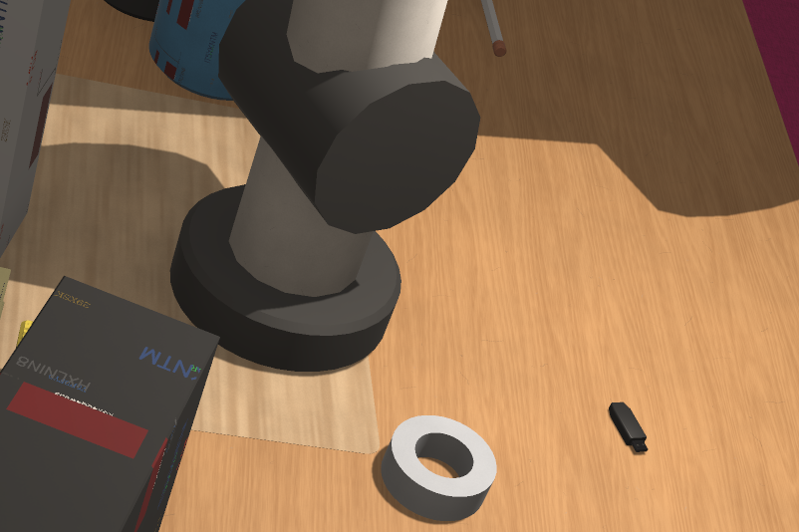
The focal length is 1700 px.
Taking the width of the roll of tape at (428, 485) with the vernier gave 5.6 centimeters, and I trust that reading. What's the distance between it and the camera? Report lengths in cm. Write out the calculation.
True span = 5.6 cm (from the question)
Opposite edges: (390, 444), (487, 493)
Apparent span = sqrt((487 - 390)^2 + (493 - 444)^2) = 109 px
Depth = focal length * true span / apparent span = 1700 * 5.6 / 109 = 87.3 cm
